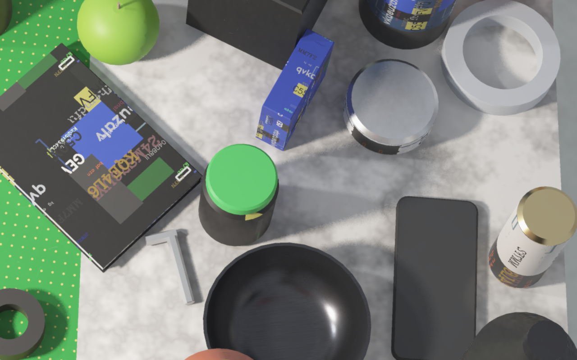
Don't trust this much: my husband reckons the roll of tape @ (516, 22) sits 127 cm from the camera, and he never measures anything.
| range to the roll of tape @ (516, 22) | 179 cm. |
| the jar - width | 7 cm. |
